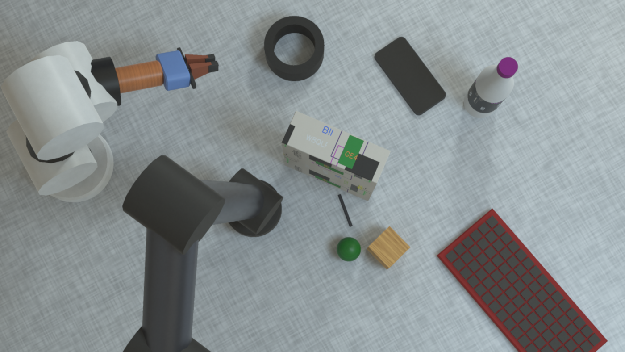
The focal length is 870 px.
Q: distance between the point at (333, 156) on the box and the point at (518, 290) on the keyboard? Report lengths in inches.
16.9 in

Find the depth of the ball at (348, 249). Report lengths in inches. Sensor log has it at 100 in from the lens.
100 in

